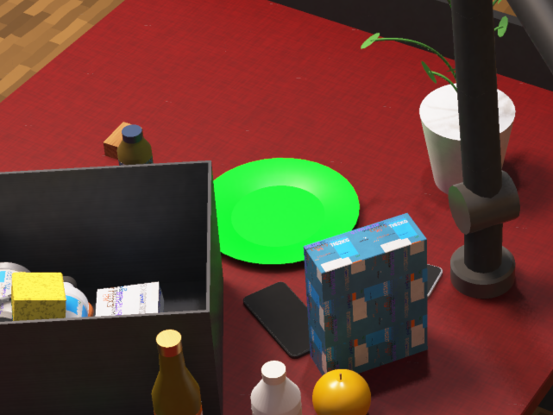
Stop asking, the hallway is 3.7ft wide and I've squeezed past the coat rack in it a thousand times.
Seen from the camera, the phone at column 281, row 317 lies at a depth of 8.4ft.
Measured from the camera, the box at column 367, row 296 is 7.9ft away.
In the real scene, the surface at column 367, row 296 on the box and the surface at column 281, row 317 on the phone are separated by 0.7ft, point to point.
